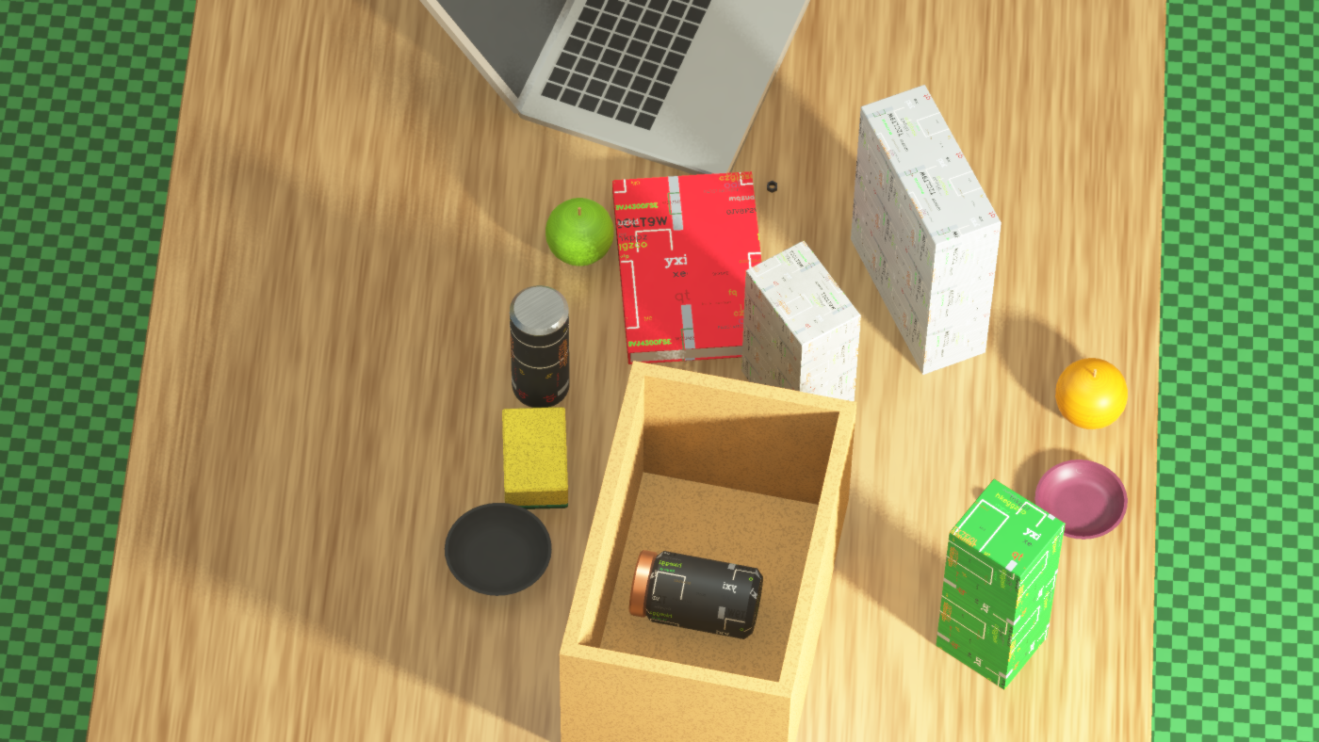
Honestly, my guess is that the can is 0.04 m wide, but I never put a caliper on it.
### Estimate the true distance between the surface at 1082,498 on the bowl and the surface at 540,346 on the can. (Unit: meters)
0.51 m or so.

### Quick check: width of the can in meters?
Around 0.05 m across.

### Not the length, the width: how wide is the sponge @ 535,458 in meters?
The sponge @ 535,458: about 0.06 m.

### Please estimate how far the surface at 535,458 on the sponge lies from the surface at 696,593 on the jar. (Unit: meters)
That's roughly 0.21 m.

